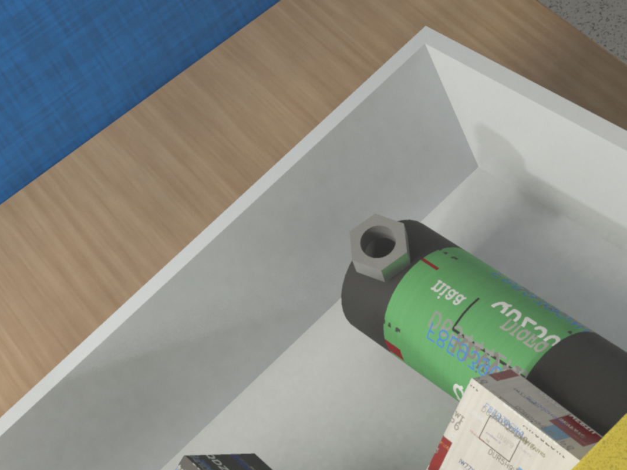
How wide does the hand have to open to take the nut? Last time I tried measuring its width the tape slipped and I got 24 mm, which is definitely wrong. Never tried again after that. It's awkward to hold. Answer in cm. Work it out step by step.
Distance from the camera ≈ 109.2 cm
Opposite edges: (351, 251), (408, 244)
Span in pixels = √((408 - 351)² + (251 - 244)²) = 57 px
Focal length ≈ 1890 px
Actual span = distance from the camera · span in pixels / focal length = 109.2 · 57 / 1890 = 3.3 cm
